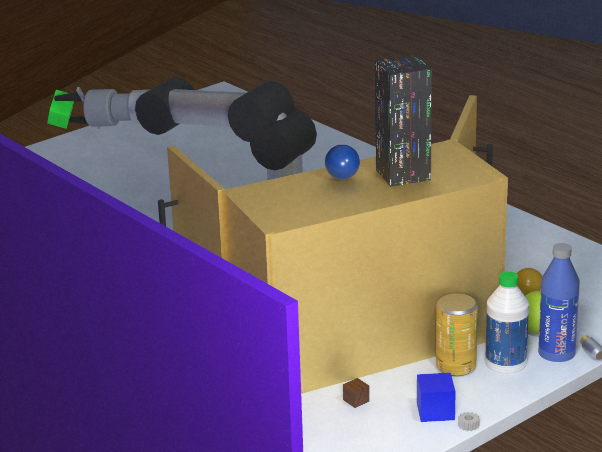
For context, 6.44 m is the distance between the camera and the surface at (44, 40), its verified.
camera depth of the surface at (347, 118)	6.22 m
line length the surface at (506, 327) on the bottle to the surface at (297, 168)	0.7 m
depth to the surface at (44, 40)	6.44 m
